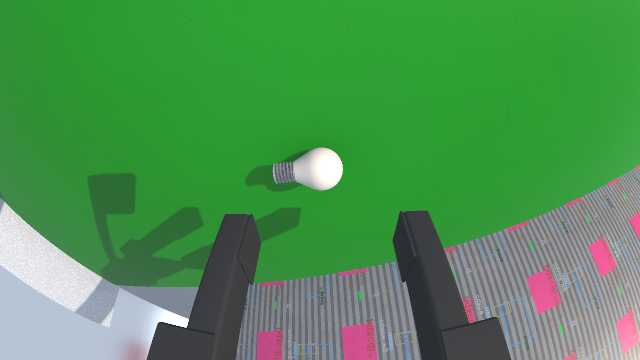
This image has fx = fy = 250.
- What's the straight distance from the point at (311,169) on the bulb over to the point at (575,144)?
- 23.7 cm
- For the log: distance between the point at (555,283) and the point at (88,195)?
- 84.4 cm
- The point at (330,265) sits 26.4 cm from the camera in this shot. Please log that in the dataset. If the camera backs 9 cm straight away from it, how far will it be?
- 35.4 cm
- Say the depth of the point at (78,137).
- 12.2 cm
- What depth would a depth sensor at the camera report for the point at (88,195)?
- 16.9 cm
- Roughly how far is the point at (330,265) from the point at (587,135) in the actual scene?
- 29.9 cm
